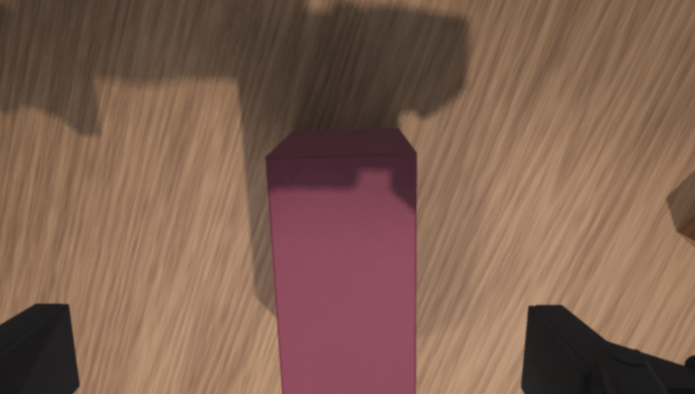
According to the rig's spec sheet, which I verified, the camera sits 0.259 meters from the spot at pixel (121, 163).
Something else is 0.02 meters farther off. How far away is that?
0.279 meters
